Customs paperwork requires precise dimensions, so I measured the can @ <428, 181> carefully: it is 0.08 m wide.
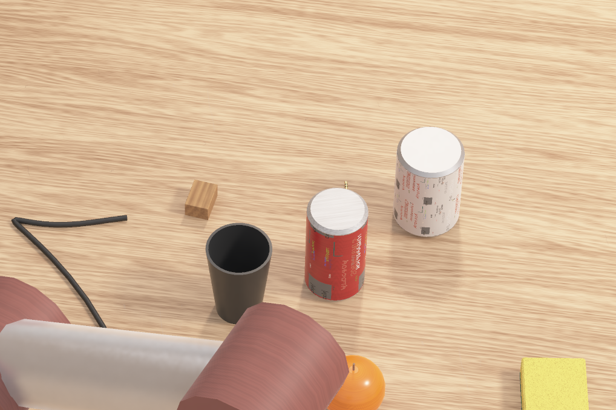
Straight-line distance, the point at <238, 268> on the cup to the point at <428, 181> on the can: 0.25 m.
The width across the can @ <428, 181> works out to 0.08 m.
